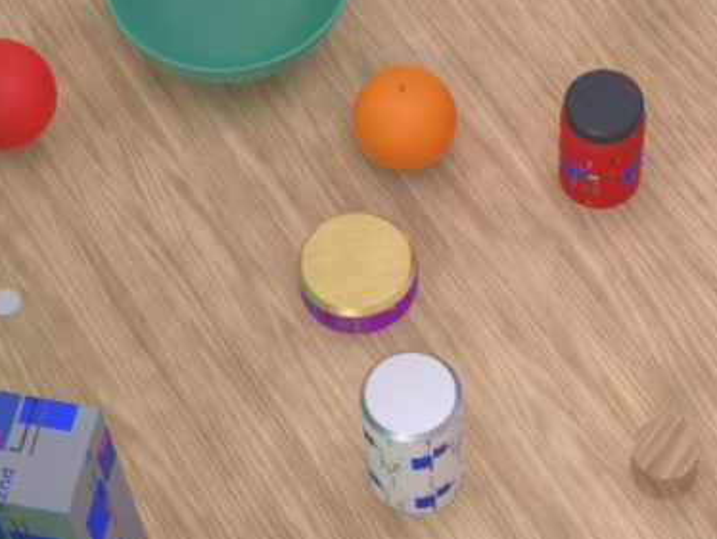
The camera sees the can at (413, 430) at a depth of 1.44 metres.
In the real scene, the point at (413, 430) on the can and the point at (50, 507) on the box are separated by 0.24 metres, point to point.
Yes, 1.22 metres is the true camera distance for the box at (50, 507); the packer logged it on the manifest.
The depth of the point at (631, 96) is 1.44 metres.
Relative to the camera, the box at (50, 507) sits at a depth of 1.22 metres.
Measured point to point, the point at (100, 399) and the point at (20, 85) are 0.22 metres apart.
